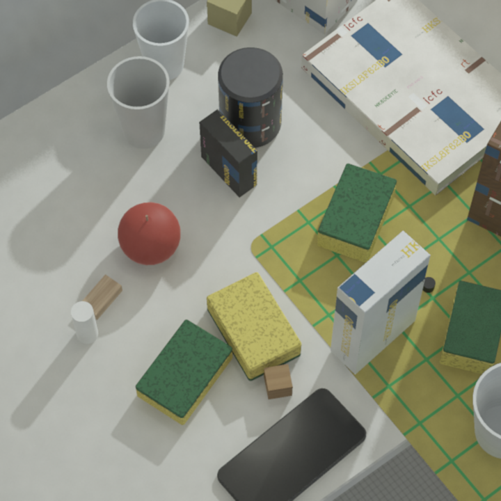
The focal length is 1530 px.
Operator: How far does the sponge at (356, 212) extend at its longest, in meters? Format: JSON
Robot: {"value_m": 0.1}
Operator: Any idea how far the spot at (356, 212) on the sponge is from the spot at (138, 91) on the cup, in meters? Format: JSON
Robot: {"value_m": 0.3}
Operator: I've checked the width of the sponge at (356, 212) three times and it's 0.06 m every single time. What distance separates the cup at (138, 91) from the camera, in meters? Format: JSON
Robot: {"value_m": 1.68}
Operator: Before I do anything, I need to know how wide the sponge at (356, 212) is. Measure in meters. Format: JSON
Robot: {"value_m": 0.06}
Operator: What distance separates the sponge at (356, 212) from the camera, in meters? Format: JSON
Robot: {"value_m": 1.61}
